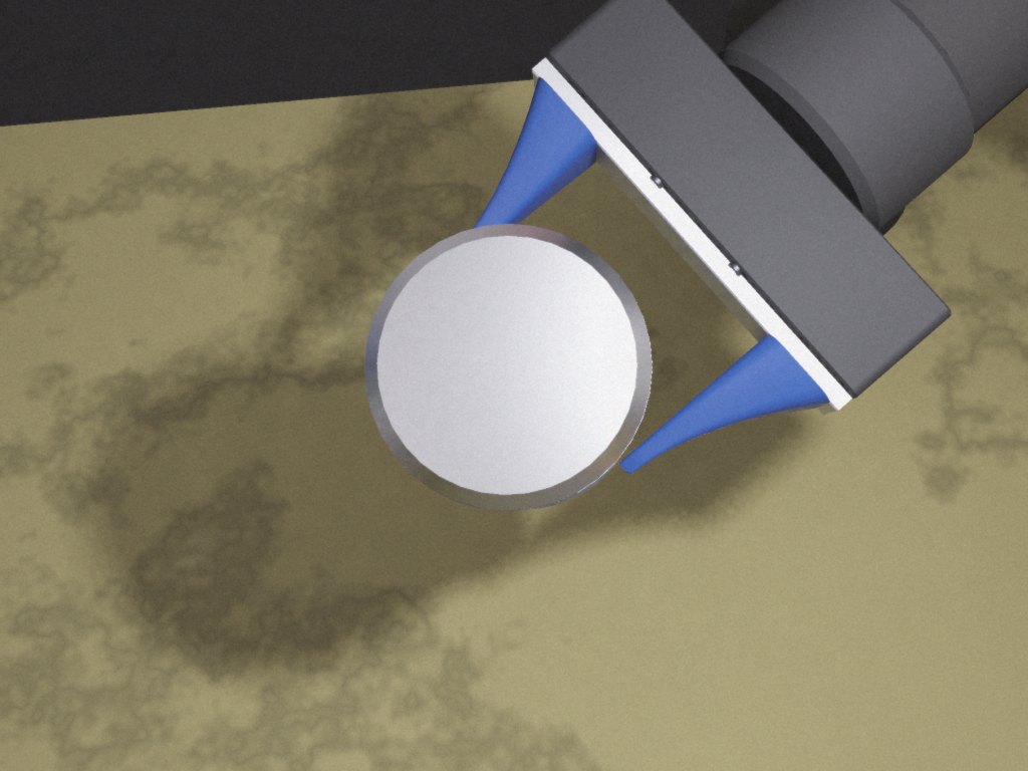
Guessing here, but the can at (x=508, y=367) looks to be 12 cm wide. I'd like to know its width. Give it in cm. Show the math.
Depth ≈ 33.8 cm
Opposite edges: (378, 306), (636, 427)
Size in pixels = √((636 − 378)² + (427 − 306)²) = 285 px
Focal length ≈ 1320 px
Physical size = depth × size in pixels / focal length = 33.8 × 285 / 1320 = 7.3 cm
